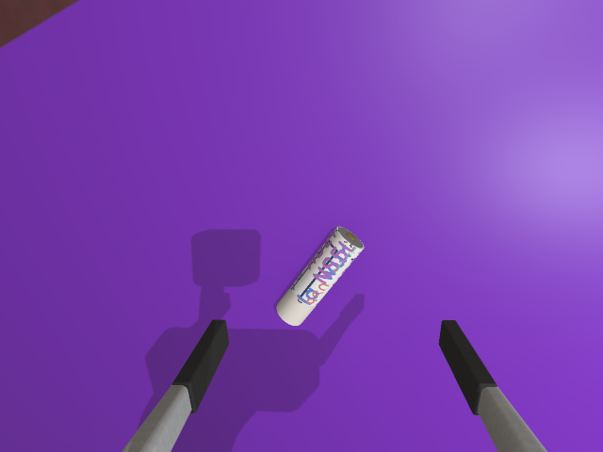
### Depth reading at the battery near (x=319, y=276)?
17.8 centimeters

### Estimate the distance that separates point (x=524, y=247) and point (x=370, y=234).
9.7 centimeters

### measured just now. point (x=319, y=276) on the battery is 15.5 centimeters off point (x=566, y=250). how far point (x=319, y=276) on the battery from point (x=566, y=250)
15.5 centimeters

